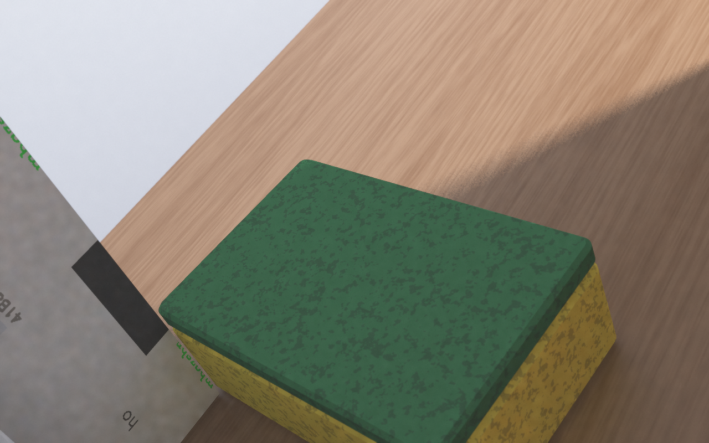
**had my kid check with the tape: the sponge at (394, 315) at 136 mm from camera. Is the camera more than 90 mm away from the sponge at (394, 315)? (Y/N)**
Y

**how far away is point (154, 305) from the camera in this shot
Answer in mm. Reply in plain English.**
That's 201 mm.

